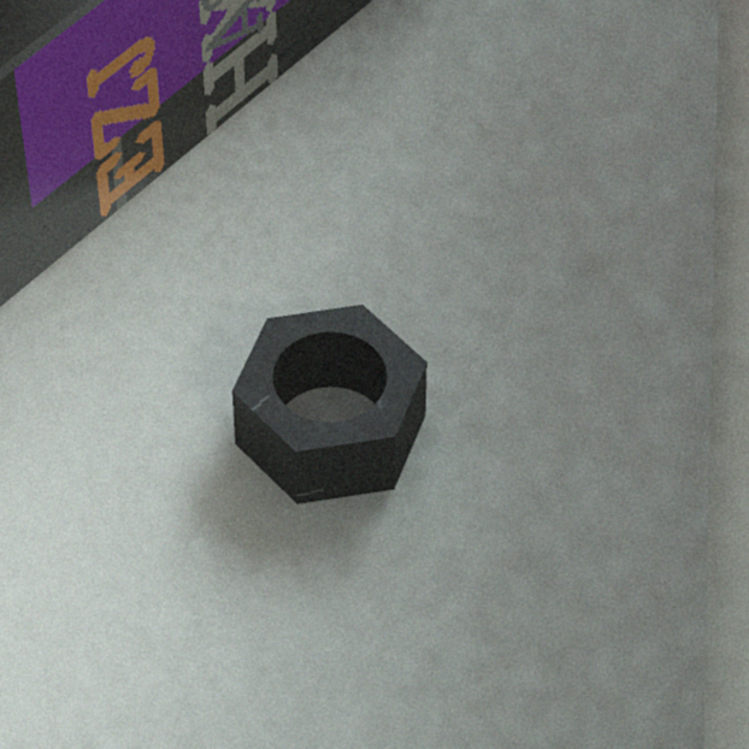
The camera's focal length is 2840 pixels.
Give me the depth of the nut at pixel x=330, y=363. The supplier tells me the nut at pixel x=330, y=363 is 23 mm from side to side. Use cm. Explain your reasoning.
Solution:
Actual size ≈ 2.3 cm (given)
Opposite edges: (234, 418), (426, 390)
Size in the image = √((426 - 234)² + (418 - 390)²) = 194 px
Depth = focal length × actual size / size in the image = 2840 × 2.3 / 194 = 33.7 cm
